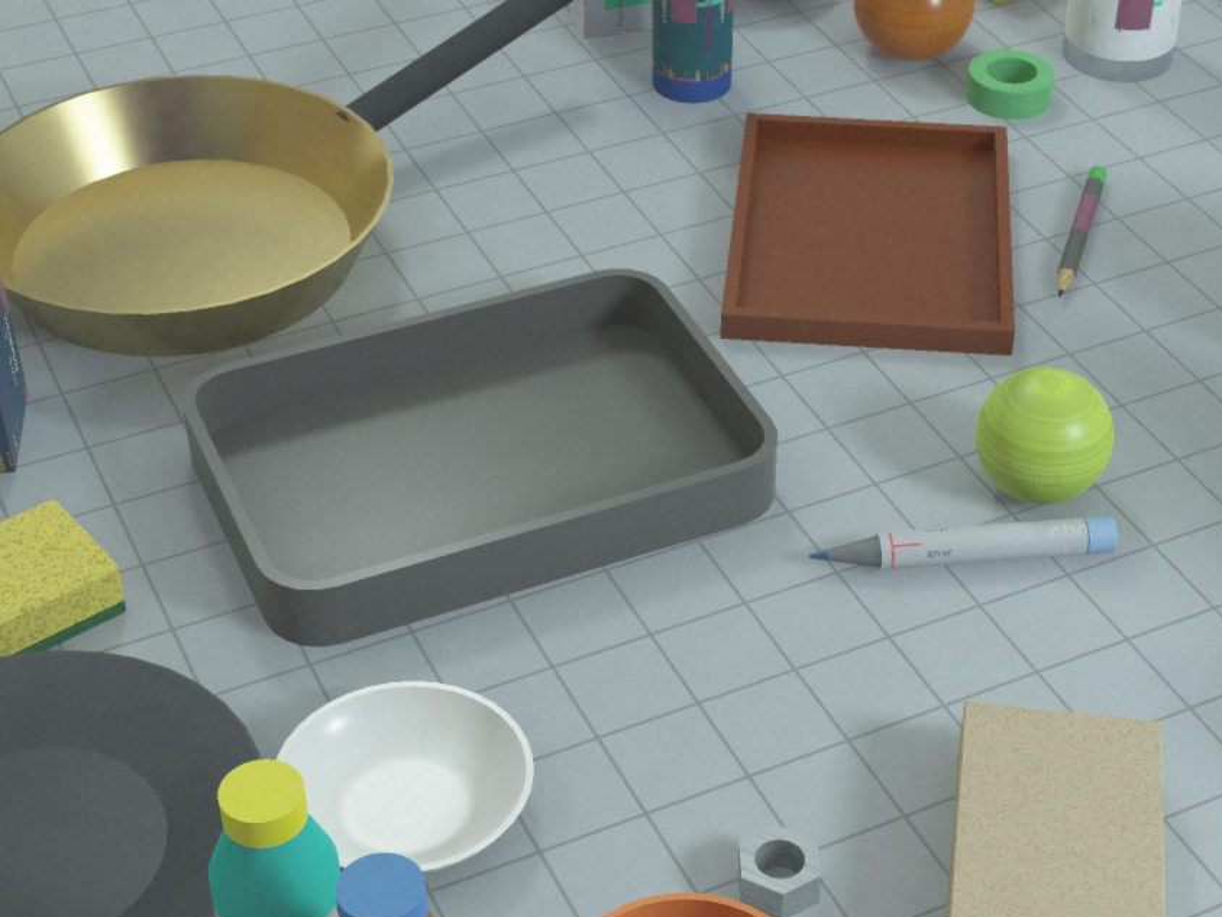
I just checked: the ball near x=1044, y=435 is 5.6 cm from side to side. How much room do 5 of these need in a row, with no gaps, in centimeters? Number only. 28
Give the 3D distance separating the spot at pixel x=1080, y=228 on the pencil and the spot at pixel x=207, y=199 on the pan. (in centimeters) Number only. 43.3
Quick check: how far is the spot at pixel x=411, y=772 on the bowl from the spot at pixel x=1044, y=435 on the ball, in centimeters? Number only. 29.3
